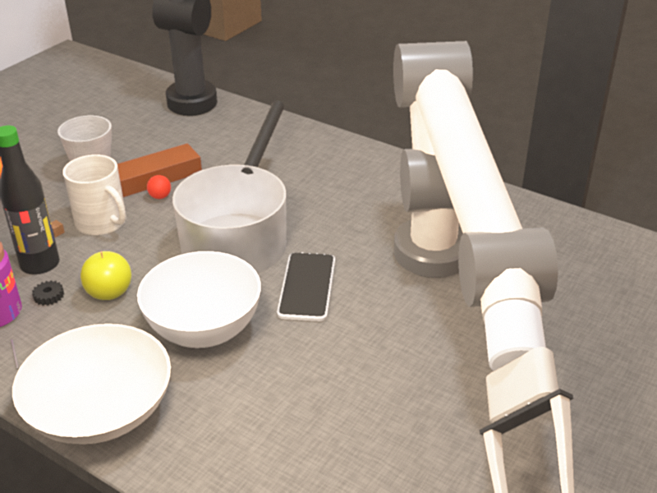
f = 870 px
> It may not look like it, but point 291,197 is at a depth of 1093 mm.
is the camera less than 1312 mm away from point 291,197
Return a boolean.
true
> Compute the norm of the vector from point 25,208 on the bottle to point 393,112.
1503 mm
